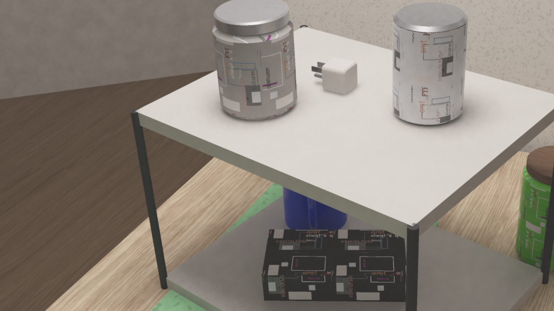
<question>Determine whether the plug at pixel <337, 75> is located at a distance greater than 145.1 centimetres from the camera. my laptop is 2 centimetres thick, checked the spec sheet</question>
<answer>No.</answer>
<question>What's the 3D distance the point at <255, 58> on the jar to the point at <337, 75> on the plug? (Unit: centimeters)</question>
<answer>Between the point at <255, 58> on the jar and the point at <337, 75> on the plug, the distance is 11.4 centimetres.</answer>
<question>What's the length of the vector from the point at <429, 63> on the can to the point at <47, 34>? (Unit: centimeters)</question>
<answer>Straight-line distance, the point at <429, 63> on the can to the point at <47, 34>: 290.1 centimetres.</answer>
